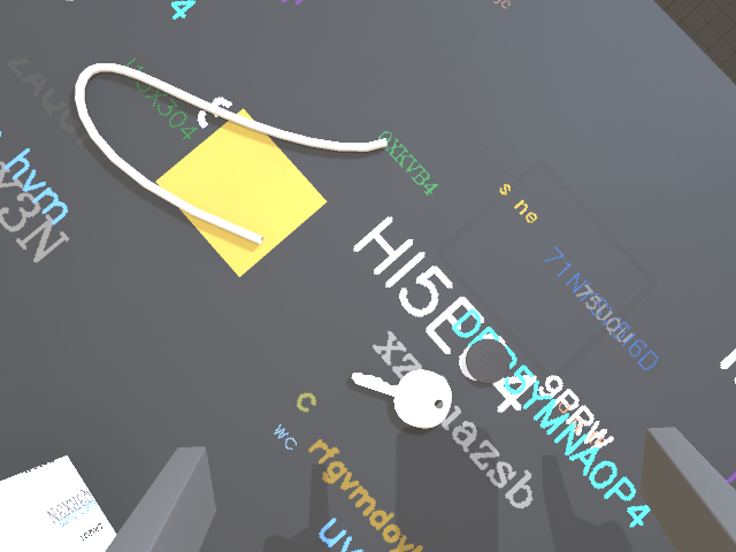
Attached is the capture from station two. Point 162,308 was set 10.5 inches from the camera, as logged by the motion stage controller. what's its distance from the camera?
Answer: 10.5 inches
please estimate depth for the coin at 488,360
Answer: 10.2 inches
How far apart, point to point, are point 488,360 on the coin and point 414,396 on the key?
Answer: 1.5 inches
